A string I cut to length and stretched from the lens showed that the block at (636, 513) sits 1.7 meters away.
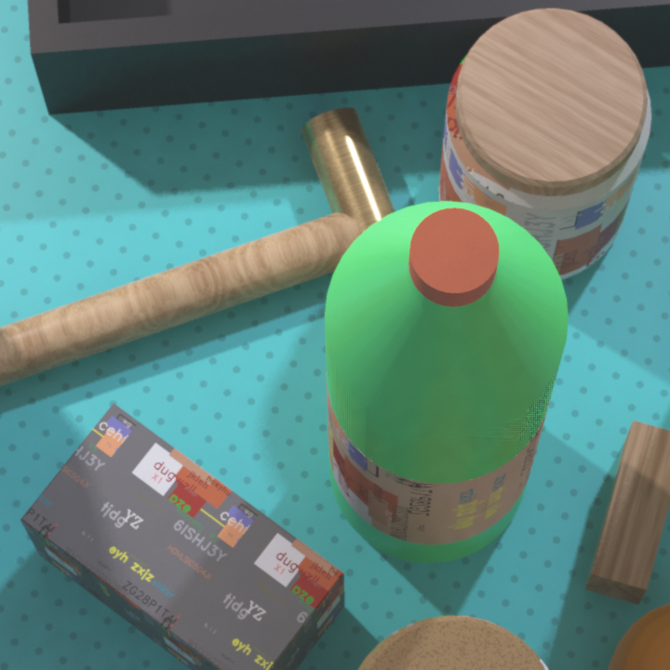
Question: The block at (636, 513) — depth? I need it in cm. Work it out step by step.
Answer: Distance from the camera = 170.0 cm (as stated)
No estimate is needed, so the answer is 170.0 cm.
